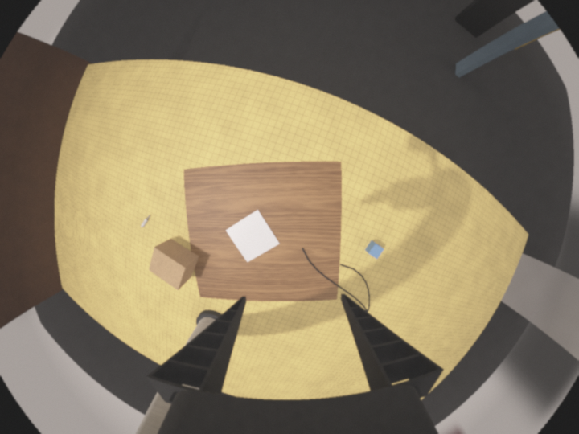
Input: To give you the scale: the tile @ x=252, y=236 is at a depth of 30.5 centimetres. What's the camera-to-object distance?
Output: 30.5 centimetres
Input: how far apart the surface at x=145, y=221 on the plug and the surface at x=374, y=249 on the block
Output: 38.5 centimetres
